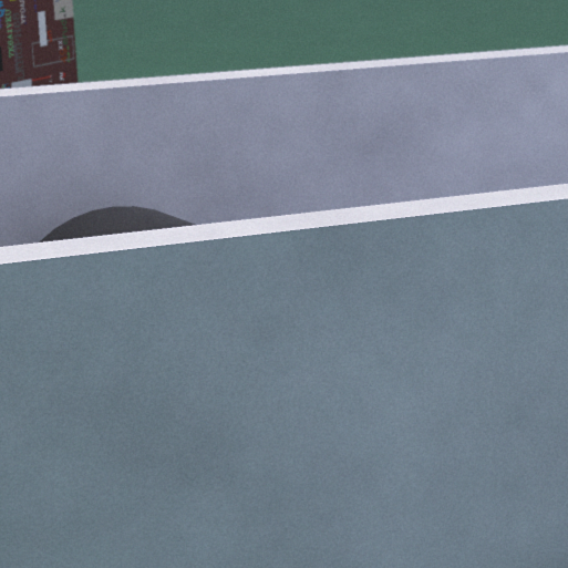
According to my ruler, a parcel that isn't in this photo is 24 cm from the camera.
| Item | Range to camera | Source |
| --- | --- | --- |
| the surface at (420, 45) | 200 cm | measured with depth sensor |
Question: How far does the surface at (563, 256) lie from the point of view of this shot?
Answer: That's 45 cm.

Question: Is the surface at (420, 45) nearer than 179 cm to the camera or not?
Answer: No.

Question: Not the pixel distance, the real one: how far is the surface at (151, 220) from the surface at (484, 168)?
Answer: 18 cm

